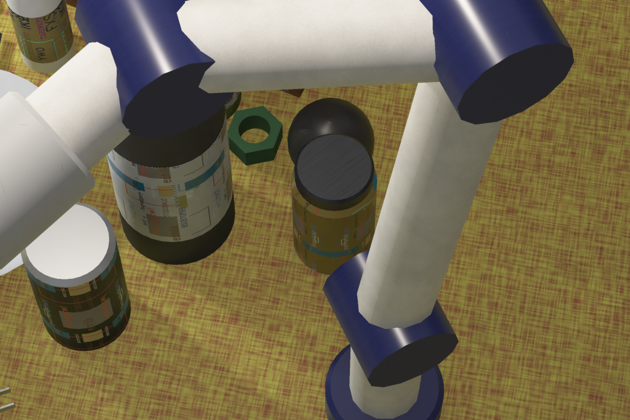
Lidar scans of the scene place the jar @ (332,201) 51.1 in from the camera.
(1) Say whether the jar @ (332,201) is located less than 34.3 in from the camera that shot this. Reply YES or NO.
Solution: NO.
